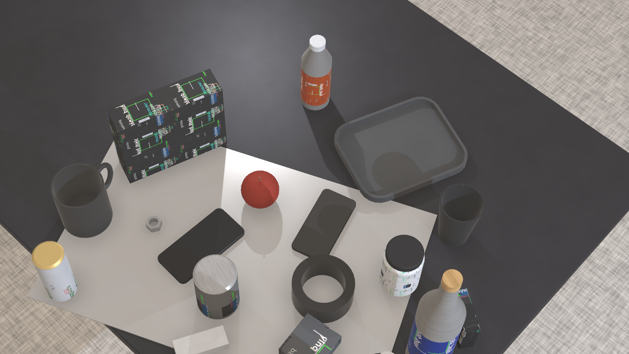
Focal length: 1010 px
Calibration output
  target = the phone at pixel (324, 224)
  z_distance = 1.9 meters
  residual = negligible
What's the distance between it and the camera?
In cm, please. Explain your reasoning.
Distance from the camera = 190.0 cm (your figure)
So the depth is 190.0 cm.
